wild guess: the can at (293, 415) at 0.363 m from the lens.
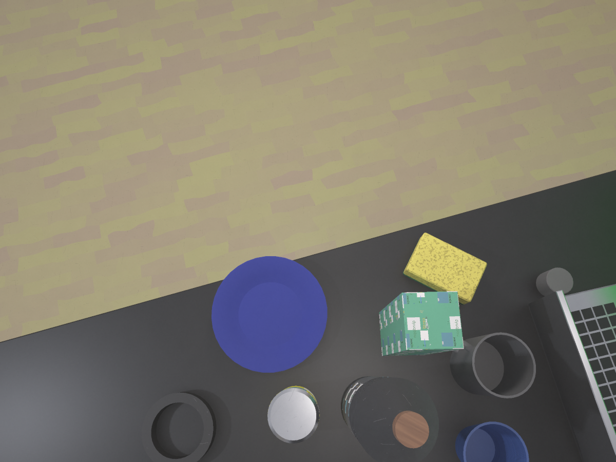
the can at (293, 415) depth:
0.609 m
